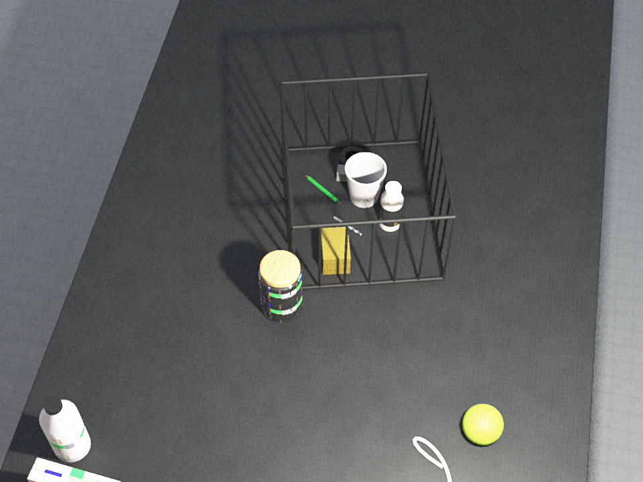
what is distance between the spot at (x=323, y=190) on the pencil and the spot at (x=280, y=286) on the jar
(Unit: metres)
0.34 m.
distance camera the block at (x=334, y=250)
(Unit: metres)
2.04 m.
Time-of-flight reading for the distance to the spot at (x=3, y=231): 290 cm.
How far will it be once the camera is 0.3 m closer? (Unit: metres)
2.6 m.
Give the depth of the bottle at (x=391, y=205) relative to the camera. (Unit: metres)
2.04 m.
